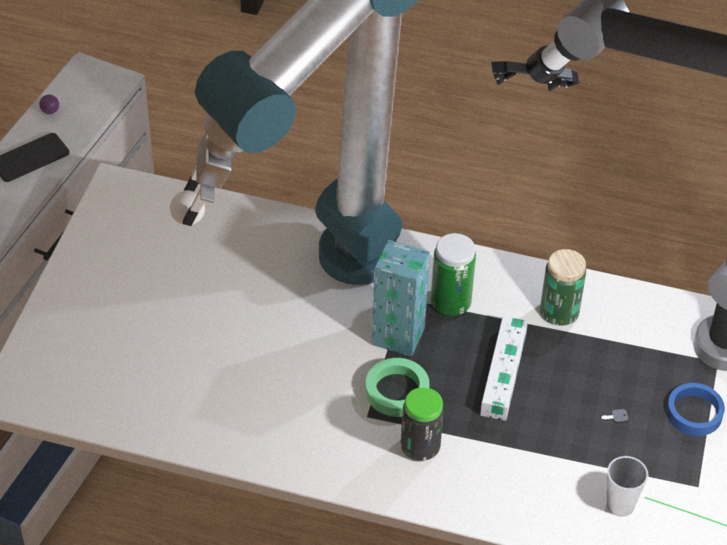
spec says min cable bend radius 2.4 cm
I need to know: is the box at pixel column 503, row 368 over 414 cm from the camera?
nope
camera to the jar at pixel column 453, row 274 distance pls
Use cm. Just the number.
318
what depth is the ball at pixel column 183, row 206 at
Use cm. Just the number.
294
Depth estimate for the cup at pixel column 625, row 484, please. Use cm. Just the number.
301
